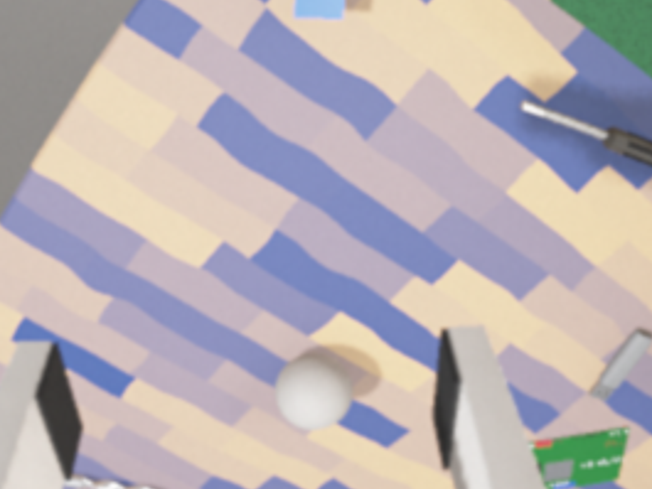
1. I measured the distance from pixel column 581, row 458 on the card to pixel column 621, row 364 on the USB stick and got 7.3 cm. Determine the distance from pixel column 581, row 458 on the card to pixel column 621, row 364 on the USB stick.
7.3 cm.
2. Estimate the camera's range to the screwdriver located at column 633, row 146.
27 cm.
